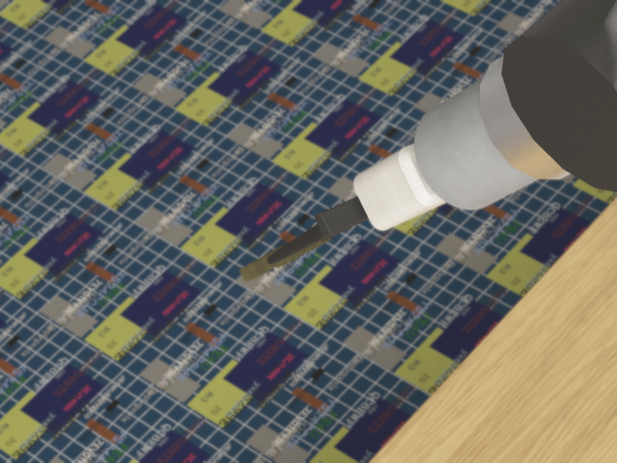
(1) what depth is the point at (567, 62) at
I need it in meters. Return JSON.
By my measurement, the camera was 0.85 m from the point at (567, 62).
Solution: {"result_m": 0.85}
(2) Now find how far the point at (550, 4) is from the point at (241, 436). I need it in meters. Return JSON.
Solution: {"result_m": 0.698}
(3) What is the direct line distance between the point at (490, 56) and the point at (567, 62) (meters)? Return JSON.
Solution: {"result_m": 1.743}
